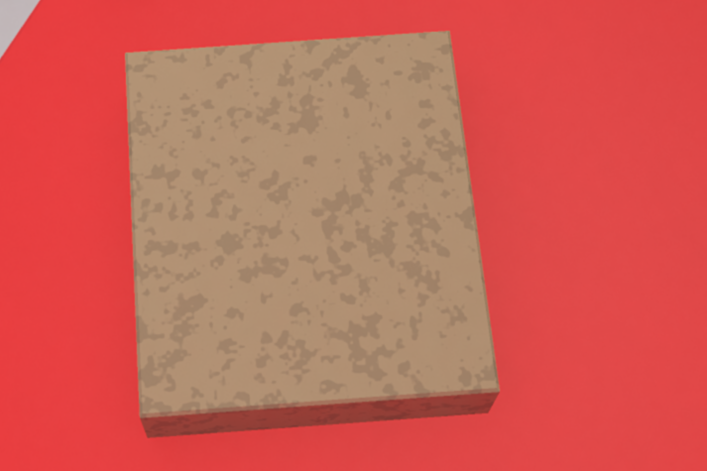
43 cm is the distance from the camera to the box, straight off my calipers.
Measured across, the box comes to 11 cm.
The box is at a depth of 43 cm.
